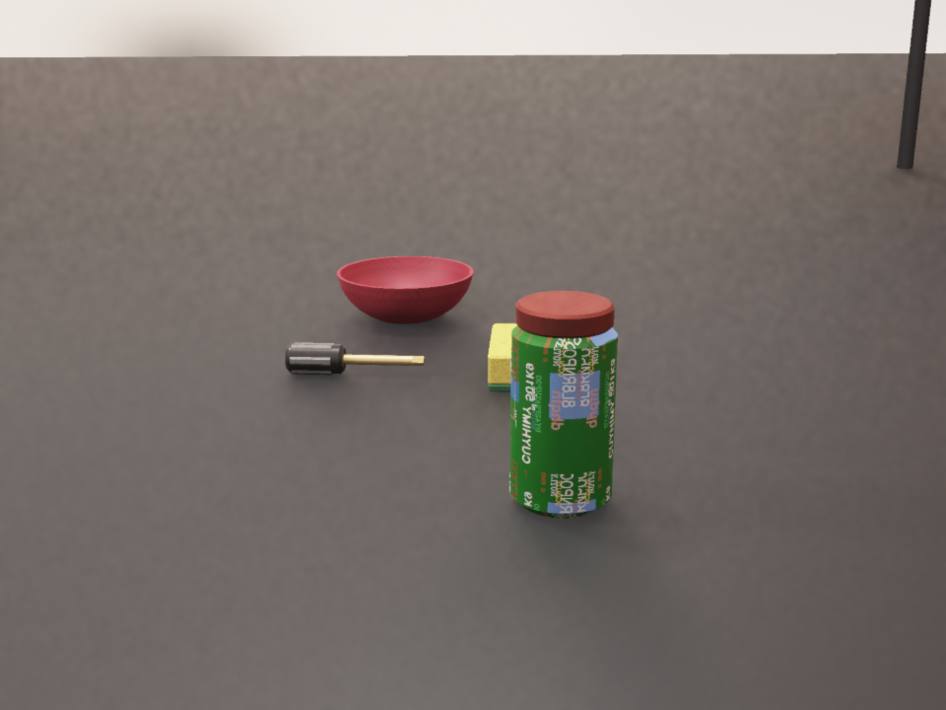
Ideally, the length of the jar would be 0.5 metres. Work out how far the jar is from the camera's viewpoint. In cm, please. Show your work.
Actual size ≈ 14.4 cm
Edge pixels: (561, 517), (565, 291)
Size in the image = √((565 − 561)² + (517 − 291)²) = 226 px
Focal length ≈ 1170 px
Depth = focal length × actual size / size in the image = 1170 × 14.4 / 226 = 74.5 cm
